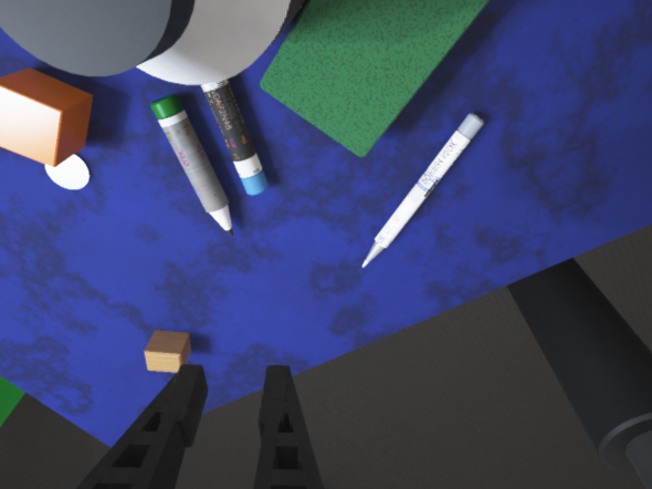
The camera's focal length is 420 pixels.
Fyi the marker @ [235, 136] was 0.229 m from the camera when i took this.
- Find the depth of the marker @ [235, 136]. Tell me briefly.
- You said it's 0.229 m.
